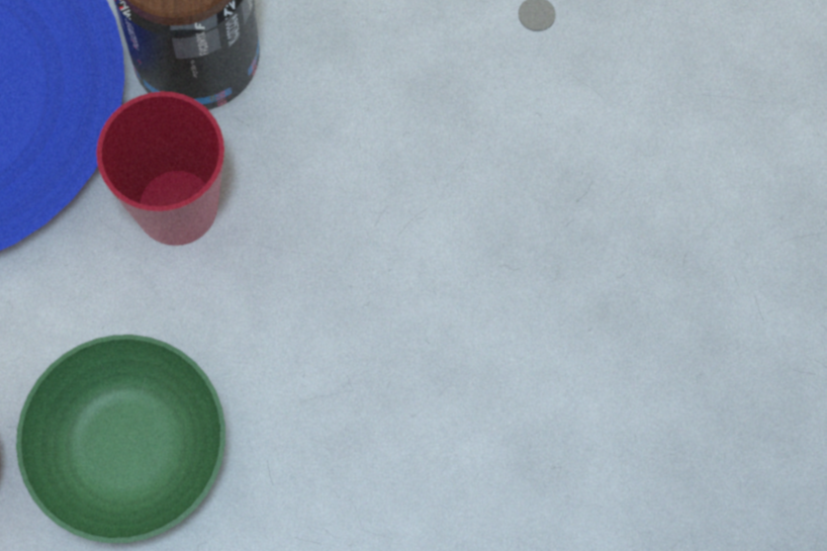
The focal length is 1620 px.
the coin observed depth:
42.6 inches.
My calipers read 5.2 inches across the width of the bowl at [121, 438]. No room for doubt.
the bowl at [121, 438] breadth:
5.2 inches.
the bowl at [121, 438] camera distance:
41.6 inches.
